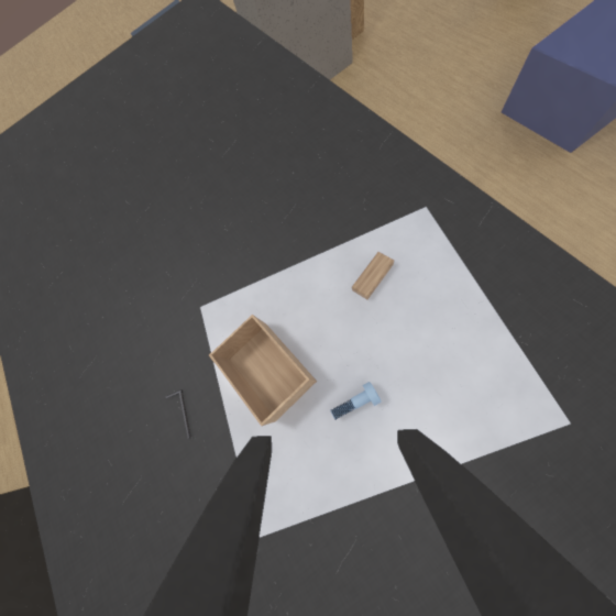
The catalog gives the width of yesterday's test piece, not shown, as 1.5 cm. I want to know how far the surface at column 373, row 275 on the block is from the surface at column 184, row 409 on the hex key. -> ~36 cm.
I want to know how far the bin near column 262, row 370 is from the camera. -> ~41.7 cm.
